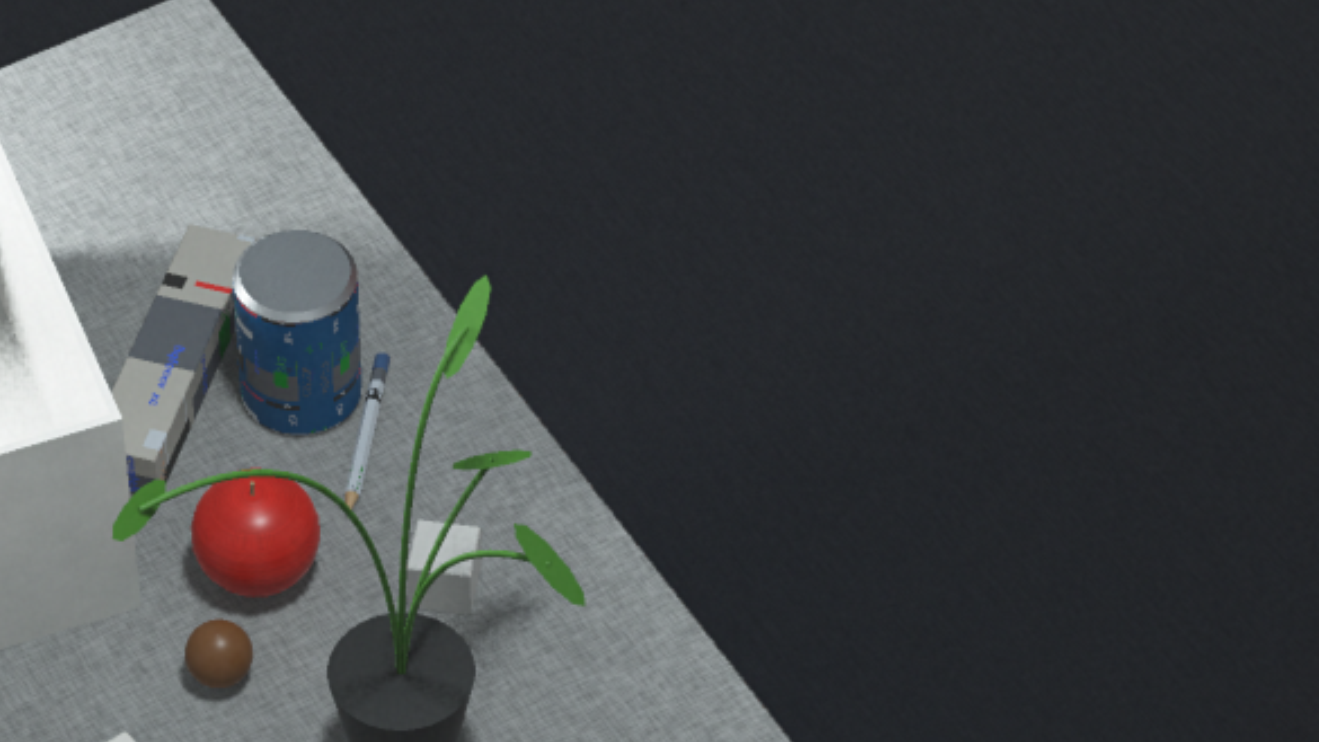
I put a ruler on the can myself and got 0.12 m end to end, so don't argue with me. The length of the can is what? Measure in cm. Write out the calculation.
Actual size = 12.0 cm, as given
No estimate is needed, so the answer is 12.0 cm.
